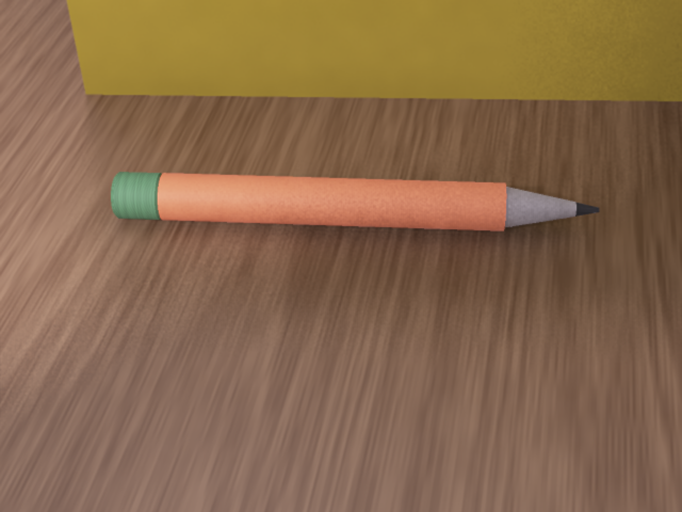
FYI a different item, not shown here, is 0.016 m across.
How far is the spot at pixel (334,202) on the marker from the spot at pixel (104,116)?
roughly 0.1 m
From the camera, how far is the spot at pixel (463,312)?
Roughly 0.3 m from the viewpoint.
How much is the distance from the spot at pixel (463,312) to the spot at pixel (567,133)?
Straight line: 0.09 m.
